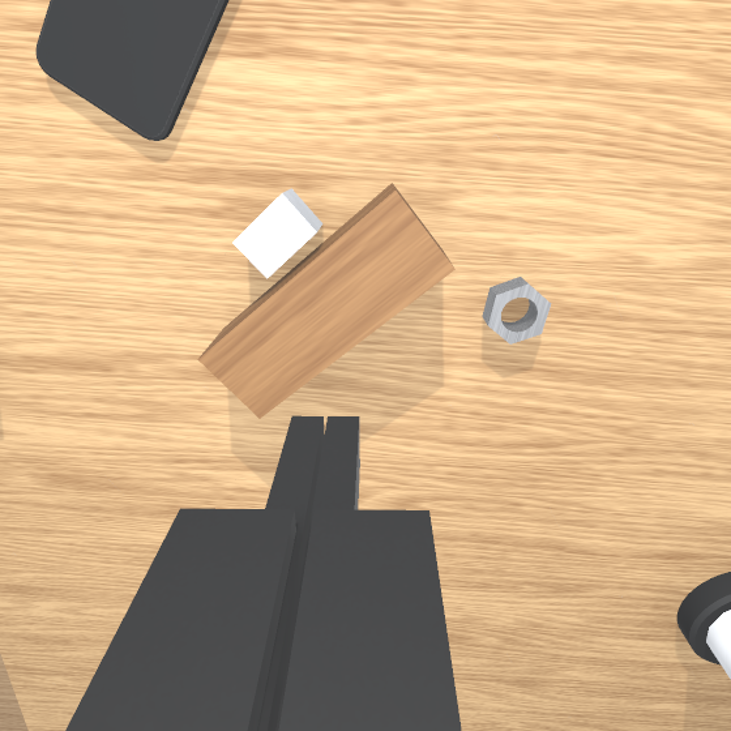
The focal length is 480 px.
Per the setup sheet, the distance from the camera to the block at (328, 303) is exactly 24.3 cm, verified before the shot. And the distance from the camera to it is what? 24.3 cm from the camera.
